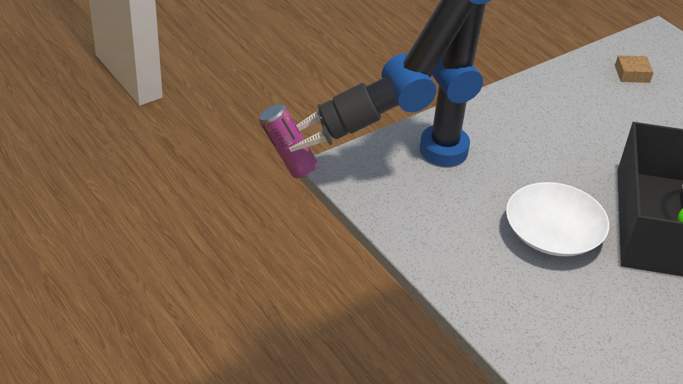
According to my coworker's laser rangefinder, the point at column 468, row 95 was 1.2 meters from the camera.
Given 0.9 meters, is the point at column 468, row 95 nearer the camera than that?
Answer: no
